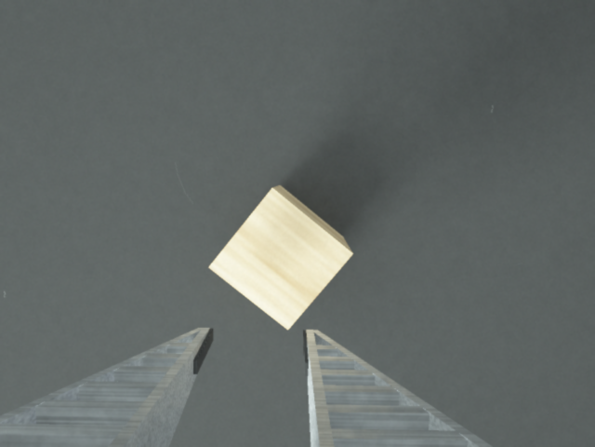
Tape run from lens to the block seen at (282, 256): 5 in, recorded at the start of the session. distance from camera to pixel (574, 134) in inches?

6 in from the camera.

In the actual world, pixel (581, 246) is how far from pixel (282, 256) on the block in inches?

I get 5.2 in.

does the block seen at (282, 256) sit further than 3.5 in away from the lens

yes

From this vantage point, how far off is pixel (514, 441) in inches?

It's 6.8 in away.

